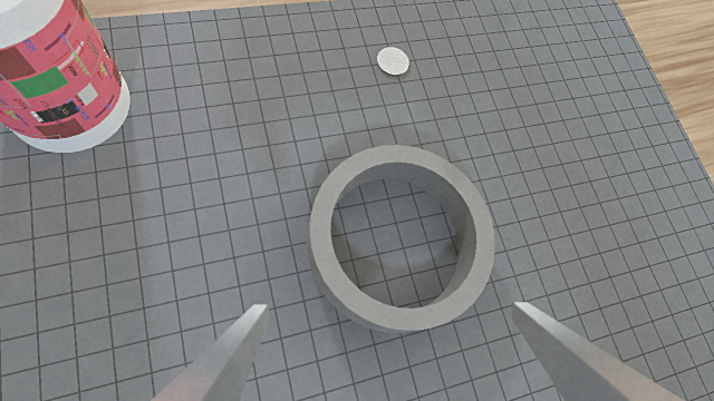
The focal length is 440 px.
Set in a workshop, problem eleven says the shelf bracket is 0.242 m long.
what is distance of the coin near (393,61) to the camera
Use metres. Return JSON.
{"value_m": 0.28}
